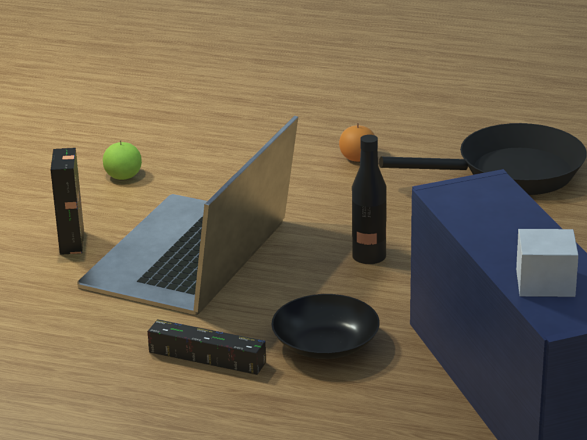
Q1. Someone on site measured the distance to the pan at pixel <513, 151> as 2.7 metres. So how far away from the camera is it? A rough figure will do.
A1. 2.7 metres

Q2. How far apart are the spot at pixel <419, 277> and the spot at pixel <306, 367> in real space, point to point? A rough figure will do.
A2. 0.2 metres

